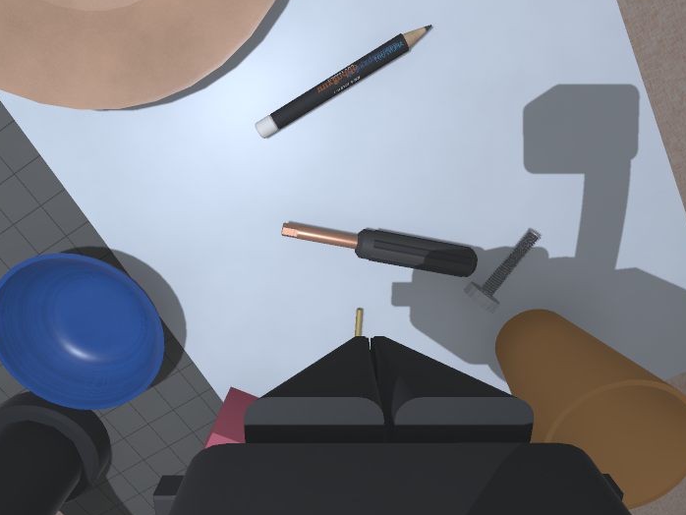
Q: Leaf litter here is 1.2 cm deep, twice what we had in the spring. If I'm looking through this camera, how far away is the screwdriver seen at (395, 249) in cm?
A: About 28.5 cm.
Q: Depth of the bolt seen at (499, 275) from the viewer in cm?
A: About 29.7 cm.
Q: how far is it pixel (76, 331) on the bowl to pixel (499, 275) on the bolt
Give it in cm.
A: About 29.2 cm.
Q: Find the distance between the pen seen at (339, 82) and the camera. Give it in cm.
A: About 26.5 cm.
